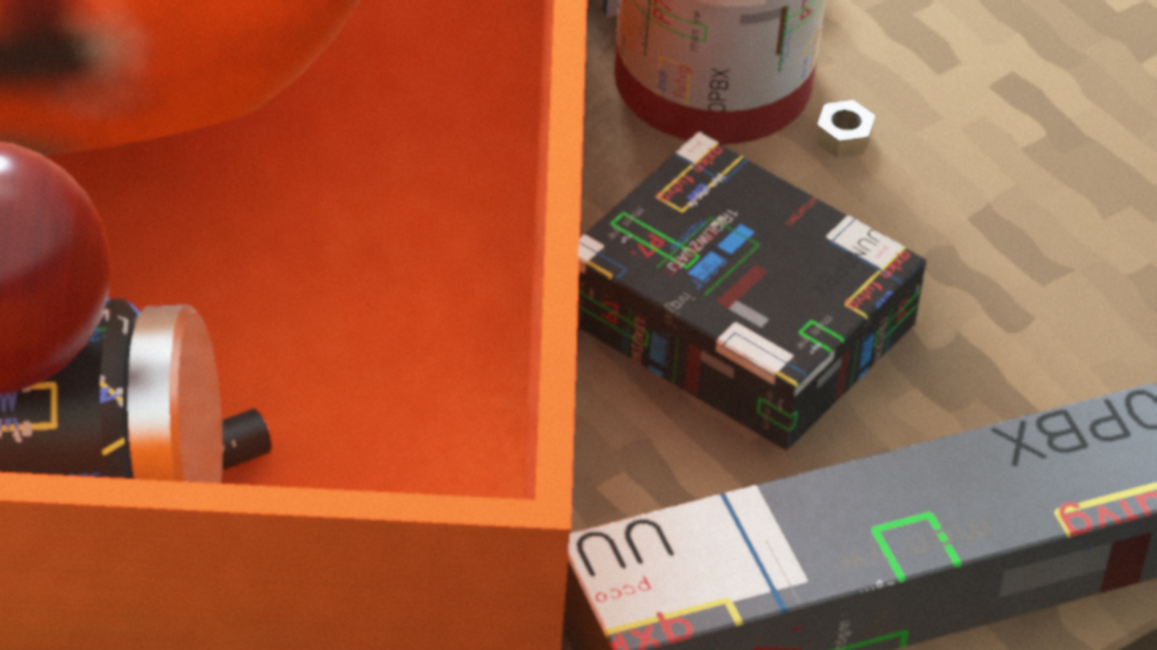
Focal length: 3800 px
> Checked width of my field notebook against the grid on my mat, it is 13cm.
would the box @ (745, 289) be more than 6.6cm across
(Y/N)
Y.
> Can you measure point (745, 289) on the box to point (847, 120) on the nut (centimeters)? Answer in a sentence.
That's roughly 11.3cm.
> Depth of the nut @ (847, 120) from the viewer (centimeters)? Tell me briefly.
122.3cm, roughly.
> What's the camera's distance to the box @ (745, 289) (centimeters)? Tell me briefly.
Approximately 113.7cm.
